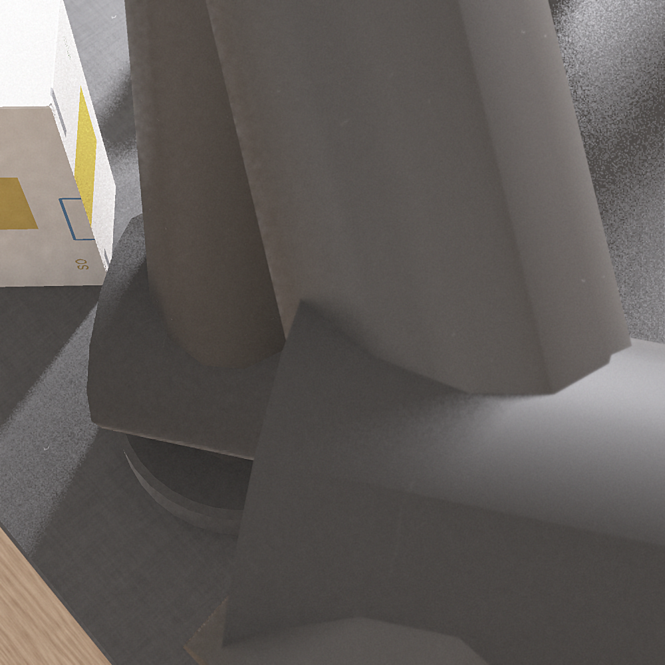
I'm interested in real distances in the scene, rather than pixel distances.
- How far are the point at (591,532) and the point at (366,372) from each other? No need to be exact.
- My estimate is 6 centimetres.
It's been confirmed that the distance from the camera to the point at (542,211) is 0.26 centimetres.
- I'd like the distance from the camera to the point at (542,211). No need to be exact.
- Roughly 28 centimetres. The 0.26 centimetres figure must have the wrong number or unit.
